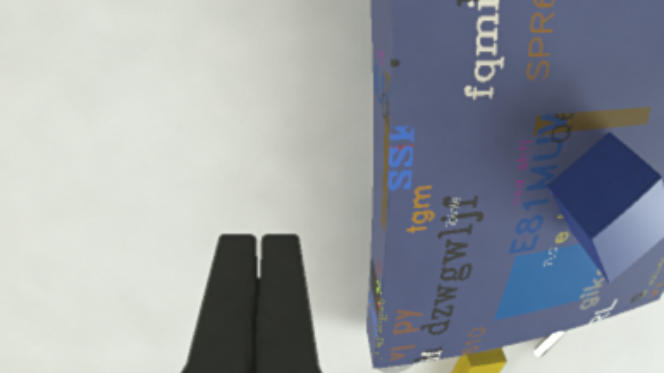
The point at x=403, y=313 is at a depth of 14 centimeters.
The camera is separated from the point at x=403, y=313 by 14 centimeters.
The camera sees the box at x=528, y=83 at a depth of 9.9 centimeters.
